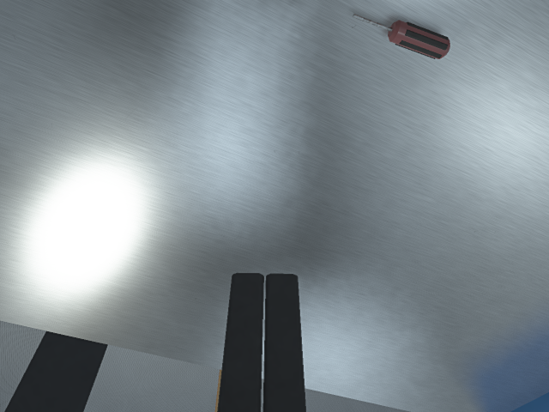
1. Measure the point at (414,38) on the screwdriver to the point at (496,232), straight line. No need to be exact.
12 inches.
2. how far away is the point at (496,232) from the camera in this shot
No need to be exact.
21 inches.
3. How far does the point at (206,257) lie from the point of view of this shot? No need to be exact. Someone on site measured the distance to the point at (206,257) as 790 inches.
I think there's been a mix-up: it looks like 22 inches, not 790 inches.
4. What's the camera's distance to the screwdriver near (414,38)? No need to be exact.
13 inches.
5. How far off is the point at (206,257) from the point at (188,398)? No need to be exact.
88 inches.
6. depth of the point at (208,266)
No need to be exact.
22 inches.
